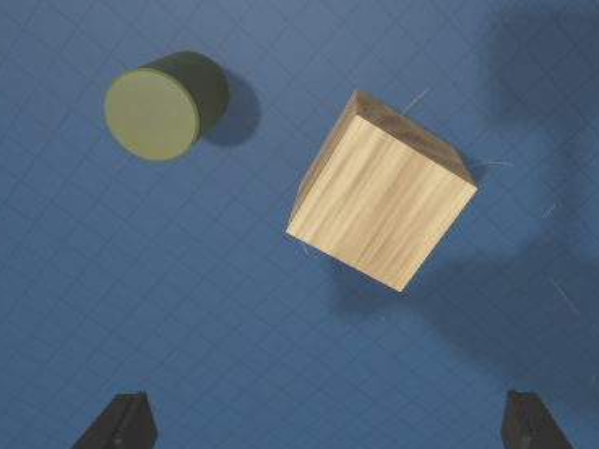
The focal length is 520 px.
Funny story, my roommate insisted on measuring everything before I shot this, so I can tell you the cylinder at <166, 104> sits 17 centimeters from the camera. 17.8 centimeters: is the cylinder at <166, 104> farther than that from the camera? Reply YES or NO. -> NO
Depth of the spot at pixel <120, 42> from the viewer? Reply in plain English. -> The depth is 20.9 centimeters.
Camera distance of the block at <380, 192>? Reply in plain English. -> 17.2 centimeters.
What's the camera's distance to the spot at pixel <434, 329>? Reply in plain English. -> The depth is 24.8 centimeters.
